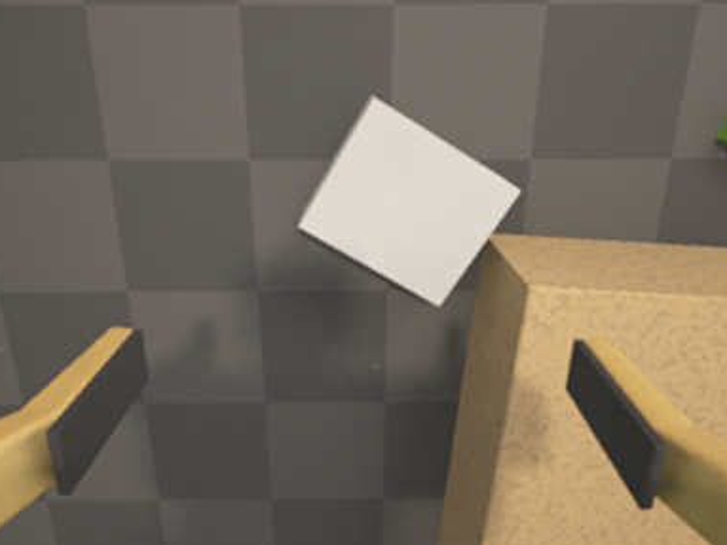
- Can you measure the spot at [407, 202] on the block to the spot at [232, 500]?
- 0.17m
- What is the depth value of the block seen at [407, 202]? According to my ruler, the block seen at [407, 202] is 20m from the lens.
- Roughly 0.188m. The 20m figure must have the wrong number or unit.
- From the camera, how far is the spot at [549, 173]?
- 0.212m
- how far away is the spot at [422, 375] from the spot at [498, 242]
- 0.07m
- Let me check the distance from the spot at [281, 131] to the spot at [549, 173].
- 0.103m
